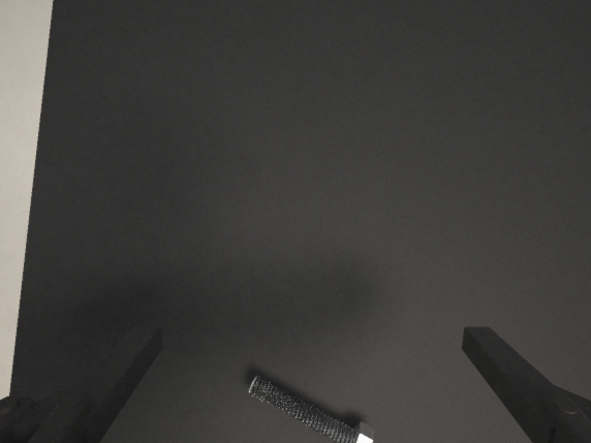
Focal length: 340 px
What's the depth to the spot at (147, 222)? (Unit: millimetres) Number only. 222
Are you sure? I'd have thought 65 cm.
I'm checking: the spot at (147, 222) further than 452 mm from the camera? No.
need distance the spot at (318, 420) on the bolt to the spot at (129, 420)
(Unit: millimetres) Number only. 97
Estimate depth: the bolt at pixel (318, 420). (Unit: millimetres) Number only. 172
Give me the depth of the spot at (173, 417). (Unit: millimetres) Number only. 181
